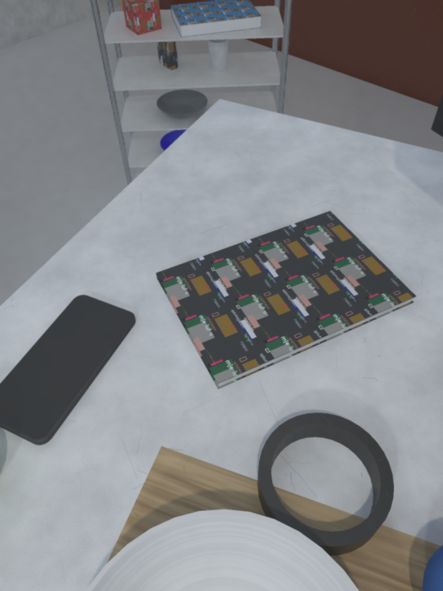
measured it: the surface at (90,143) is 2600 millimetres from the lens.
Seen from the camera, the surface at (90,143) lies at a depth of 2600 millimetres.
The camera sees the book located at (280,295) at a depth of 572 millimetres.
